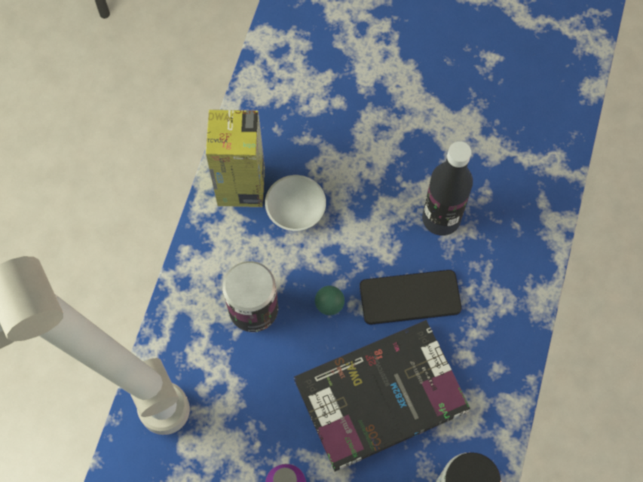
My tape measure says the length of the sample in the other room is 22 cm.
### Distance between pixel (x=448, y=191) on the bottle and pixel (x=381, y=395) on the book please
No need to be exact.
around 30 cm

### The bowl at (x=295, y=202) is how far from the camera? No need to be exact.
around 165 cm

